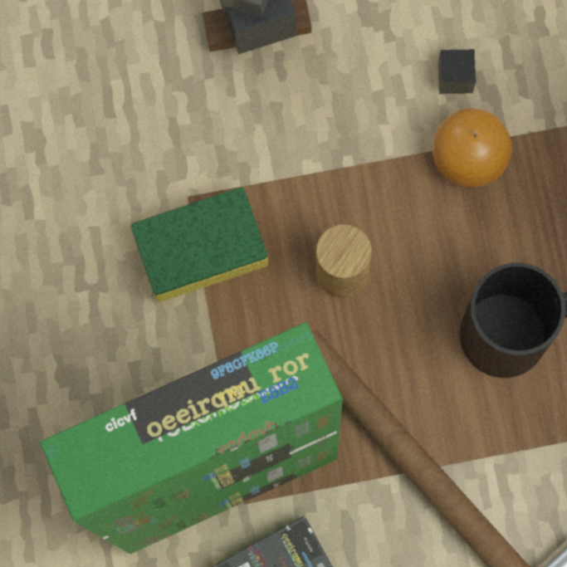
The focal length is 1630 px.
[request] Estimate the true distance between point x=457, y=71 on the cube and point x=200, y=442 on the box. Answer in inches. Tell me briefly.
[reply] ~18.9 inches
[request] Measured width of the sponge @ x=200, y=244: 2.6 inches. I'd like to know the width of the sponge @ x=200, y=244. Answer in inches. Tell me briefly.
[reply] Based on your figure, 2.6 inches.
